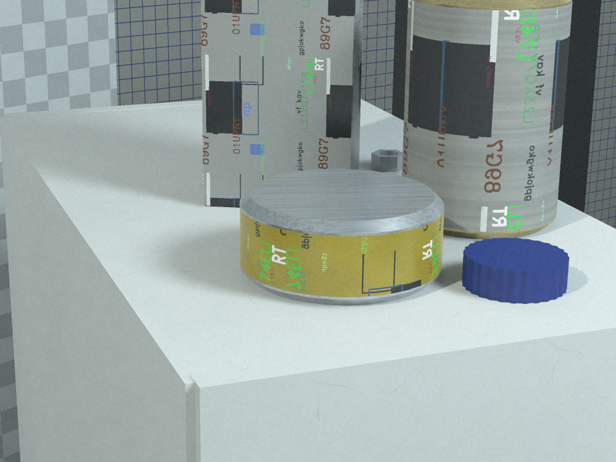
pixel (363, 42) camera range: 346.6 cm.
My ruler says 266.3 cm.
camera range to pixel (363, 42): 266.3 cm.
